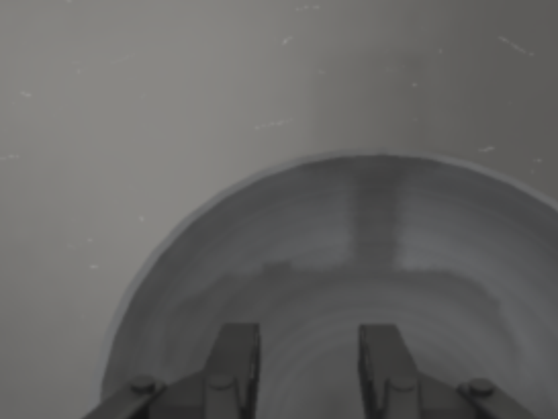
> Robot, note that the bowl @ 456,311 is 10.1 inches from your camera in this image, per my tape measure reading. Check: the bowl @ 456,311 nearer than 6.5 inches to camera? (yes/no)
No.
